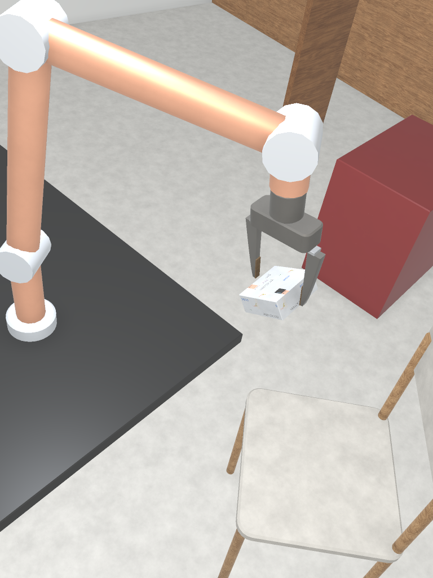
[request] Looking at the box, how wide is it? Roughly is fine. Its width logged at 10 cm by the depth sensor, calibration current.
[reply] 10 cm.
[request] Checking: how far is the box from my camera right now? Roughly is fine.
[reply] 105 cm.
